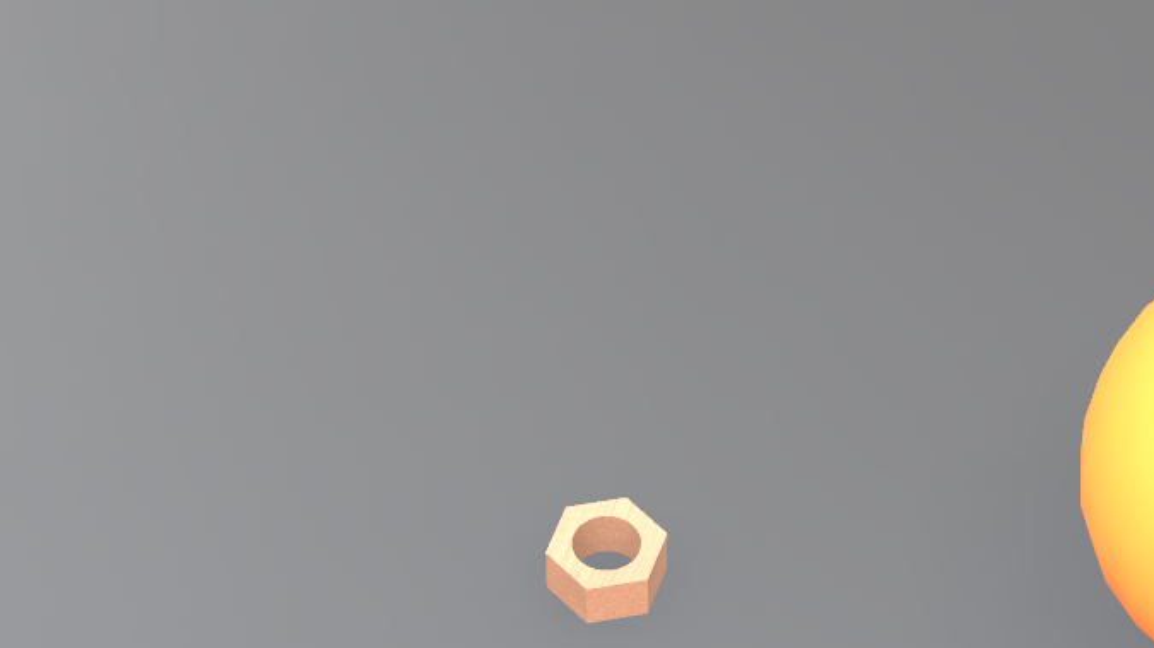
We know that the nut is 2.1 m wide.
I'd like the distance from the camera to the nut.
78.6 centimetres

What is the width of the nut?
2.1 m can't be right. It looks like about 2.1 centimetres.

